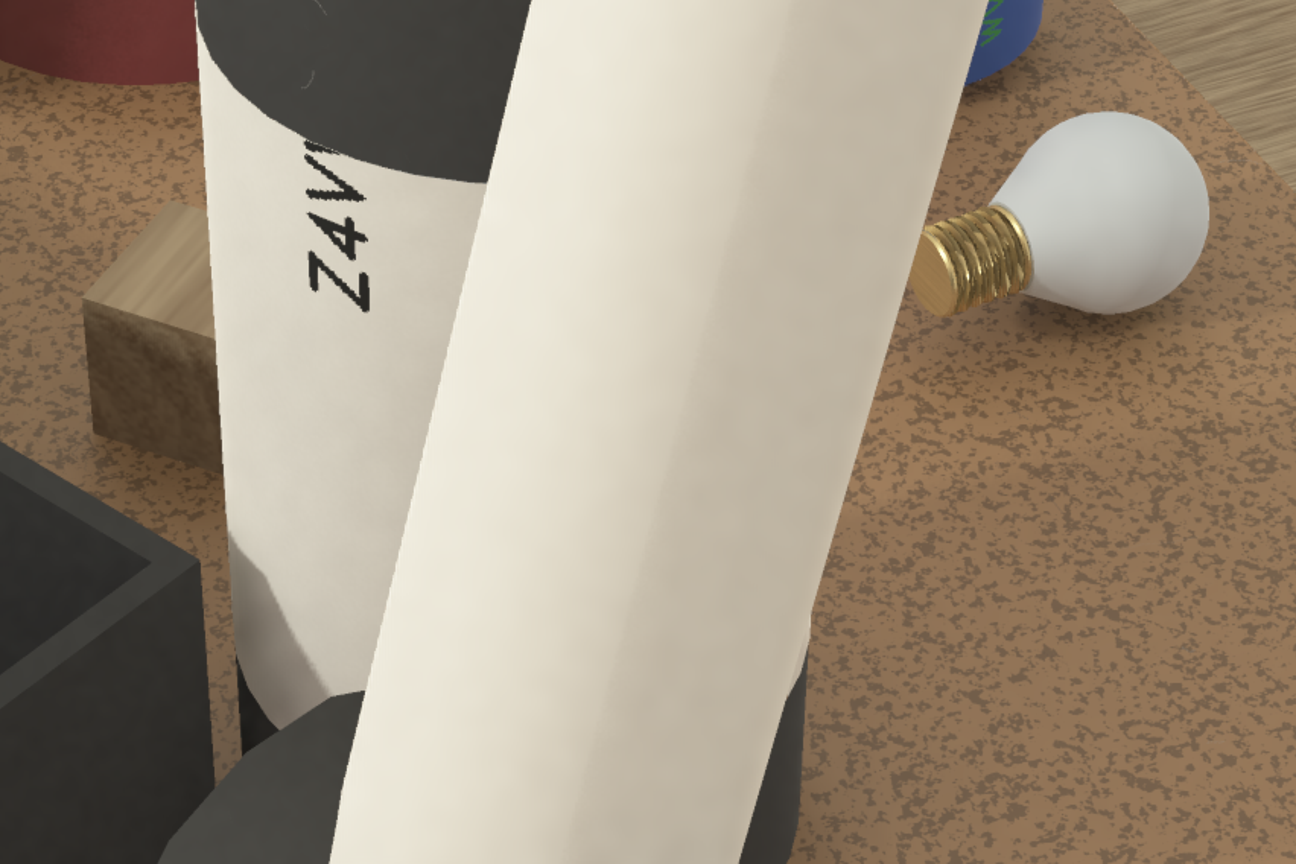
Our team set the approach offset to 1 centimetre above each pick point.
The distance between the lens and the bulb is 73.1 centimetres.
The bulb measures 3.2 centimetres across.
